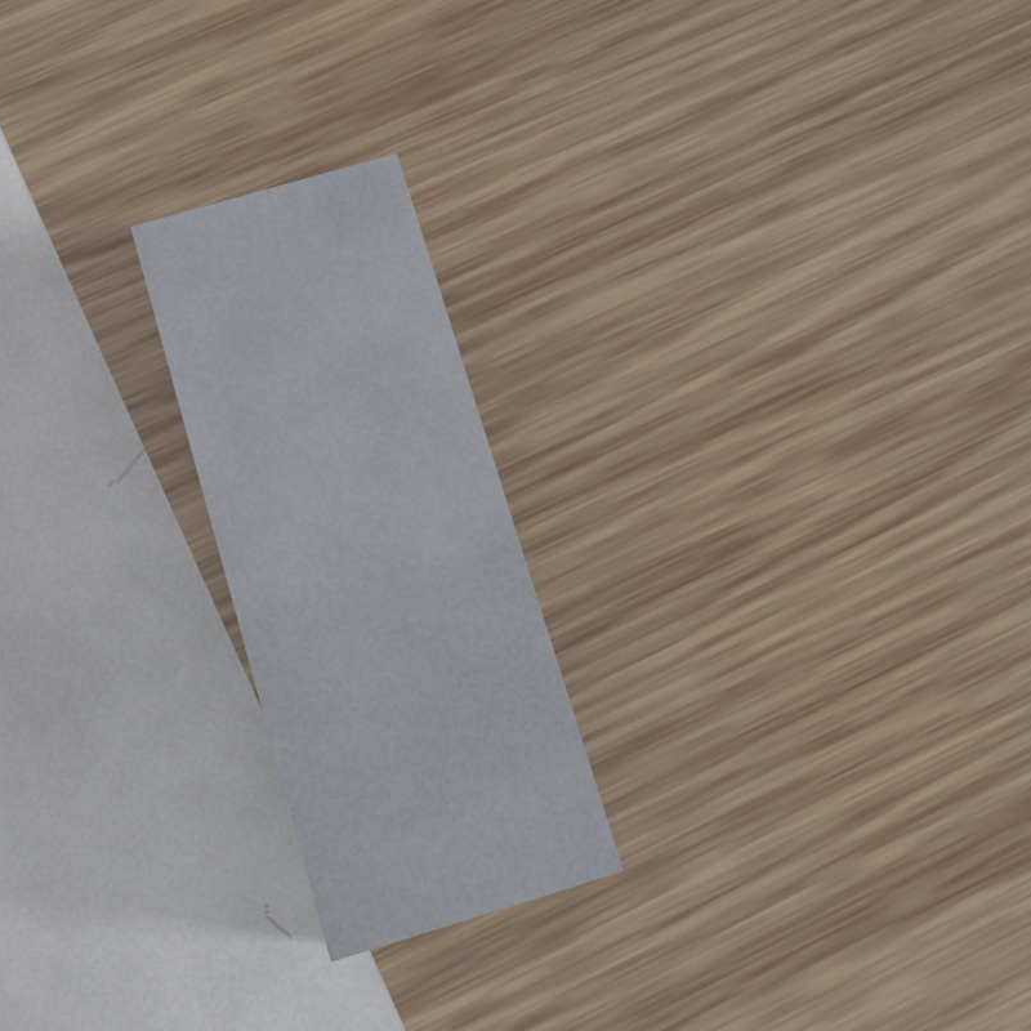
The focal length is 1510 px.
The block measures 4 centimetres across.
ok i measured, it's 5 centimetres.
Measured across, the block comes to 5 centimetres.
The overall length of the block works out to 13 centimetres.
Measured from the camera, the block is 26 centimetres away.
